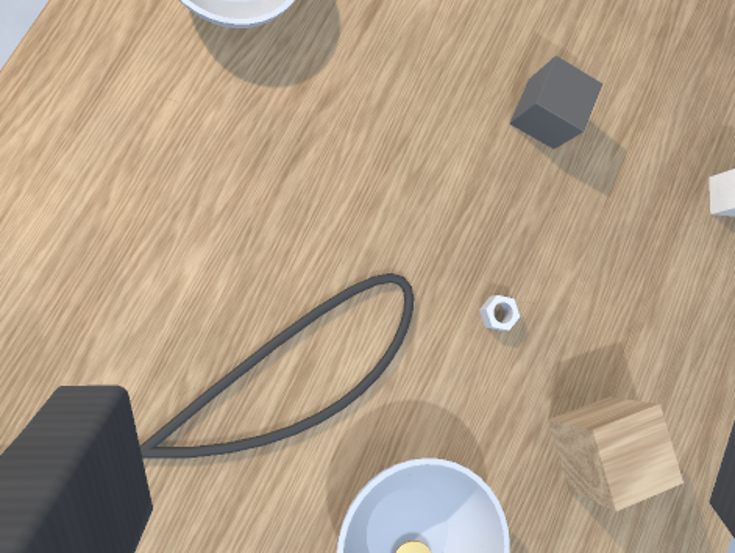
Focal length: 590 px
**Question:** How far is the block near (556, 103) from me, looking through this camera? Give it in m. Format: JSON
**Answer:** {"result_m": 0.343}

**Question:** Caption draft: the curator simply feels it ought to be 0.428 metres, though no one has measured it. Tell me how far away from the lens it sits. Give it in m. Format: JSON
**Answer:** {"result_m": 0.343}

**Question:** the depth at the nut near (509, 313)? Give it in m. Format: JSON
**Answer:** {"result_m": 0.353}

